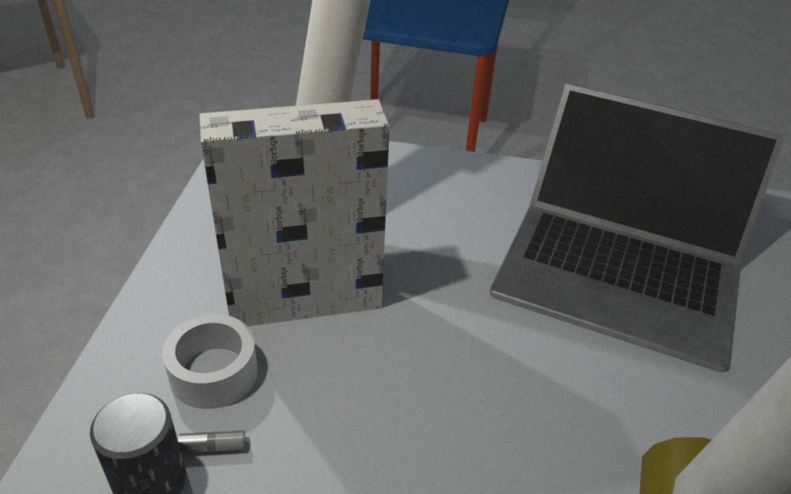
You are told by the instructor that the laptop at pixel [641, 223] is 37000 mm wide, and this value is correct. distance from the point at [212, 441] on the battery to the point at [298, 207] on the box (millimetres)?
272 mm

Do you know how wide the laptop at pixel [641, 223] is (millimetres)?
That 37000 mm doesn't fit this picture. I'd estimate 311 mm.

